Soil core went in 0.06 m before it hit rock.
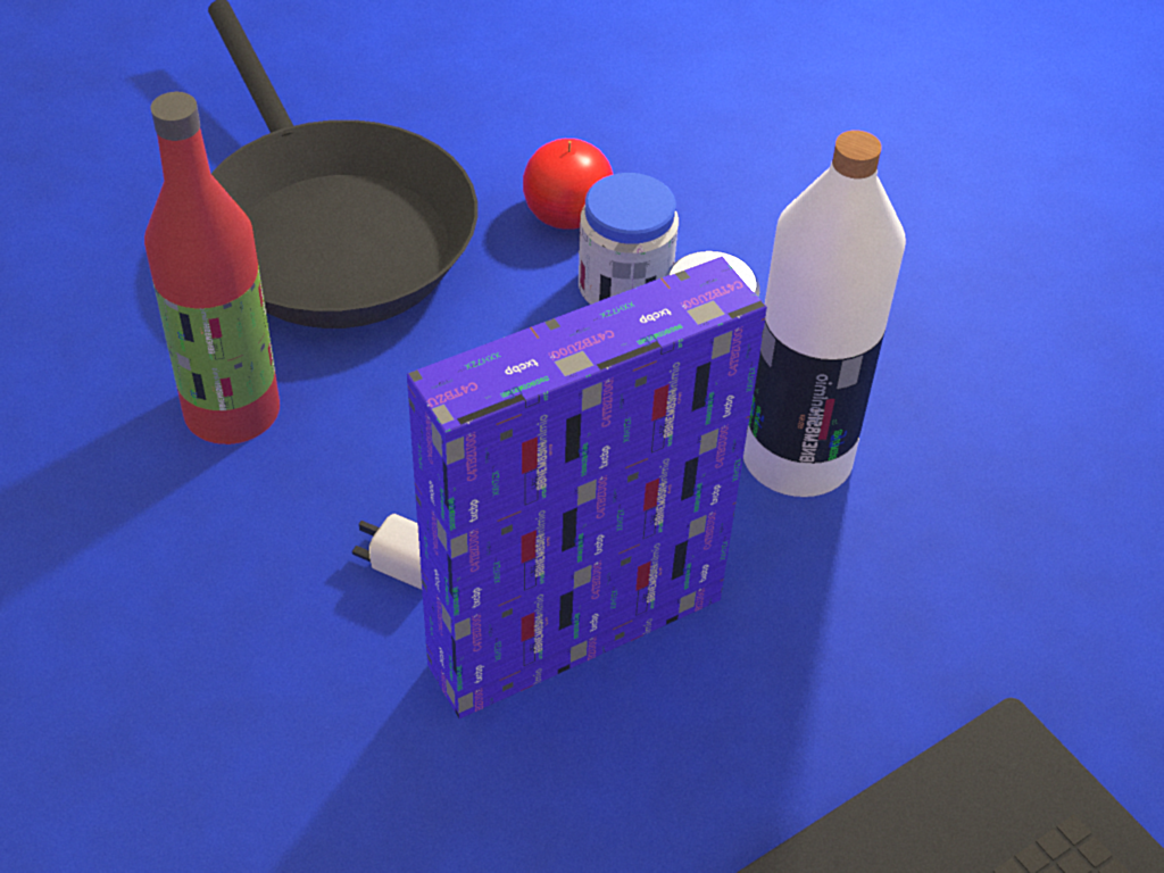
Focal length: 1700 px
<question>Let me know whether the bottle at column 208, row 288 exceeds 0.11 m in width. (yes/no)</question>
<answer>No.</answer>
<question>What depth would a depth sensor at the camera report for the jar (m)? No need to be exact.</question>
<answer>It's about 1.35 m away.</answer>
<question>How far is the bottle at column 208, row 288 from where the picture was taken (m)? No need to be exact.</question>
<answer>Close to 1.2 m.</answer>
